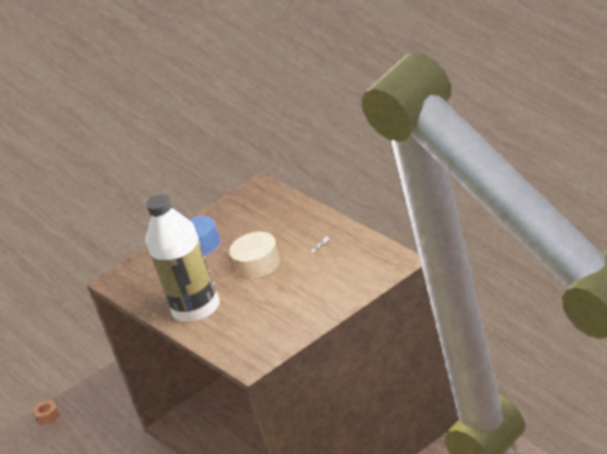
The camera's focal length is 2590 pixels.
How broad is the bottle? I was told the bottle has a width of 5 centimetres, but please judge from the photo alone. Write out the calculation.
Distance ~ 326.7 cm
Endpoints: (154, 265), (199, 249)
Span in pixels = sqrt((199 - 154)**2 + (265 - 249)**2) = 48 px
Actual span = distance * span in pixels / focal length = 326.7 * 48 / 2590 = 6.1 cm
